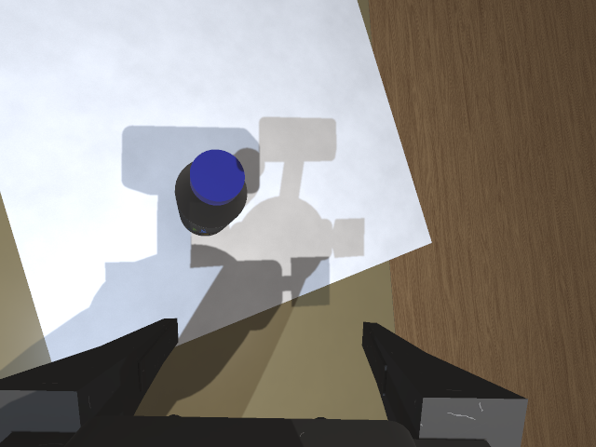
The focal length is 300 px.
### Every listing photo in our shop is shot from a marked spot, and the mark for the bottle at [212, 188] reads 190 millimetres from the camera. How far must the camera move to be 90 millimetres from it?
100 millimetres

